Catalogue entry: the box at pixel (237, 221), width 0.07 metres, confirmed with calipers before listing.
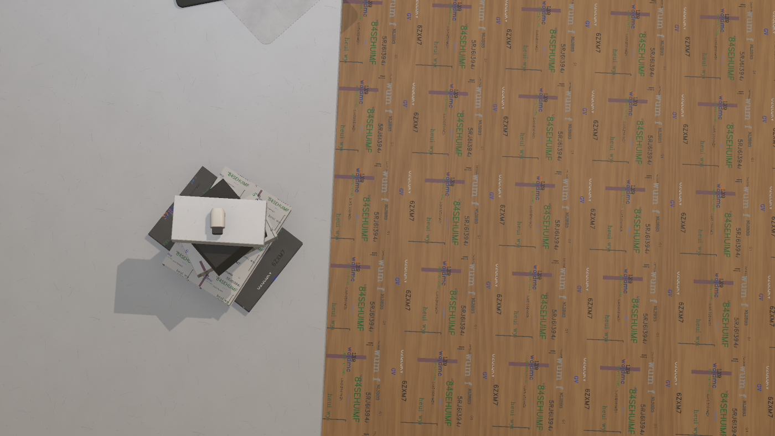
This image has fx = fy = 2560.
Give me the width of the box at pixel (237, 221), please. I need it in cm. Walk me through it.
Actual size = 7.0 cm (as stated)
Answer: 7.0 cm
